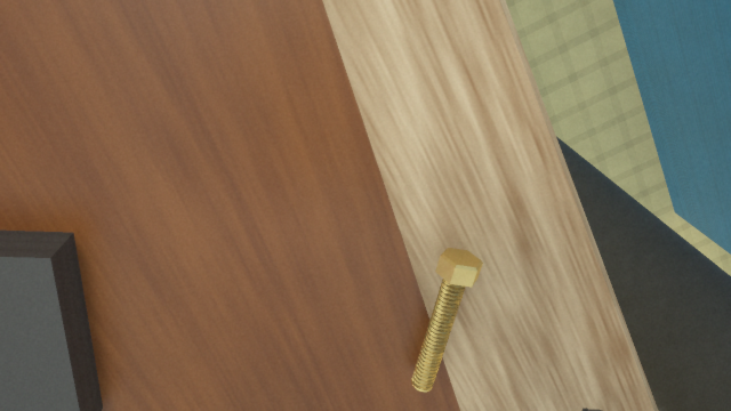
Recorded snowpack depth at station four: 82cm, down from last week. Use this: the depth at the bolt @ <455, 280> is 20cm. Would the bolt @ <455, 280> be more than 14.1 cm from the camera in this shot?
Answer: Yes.
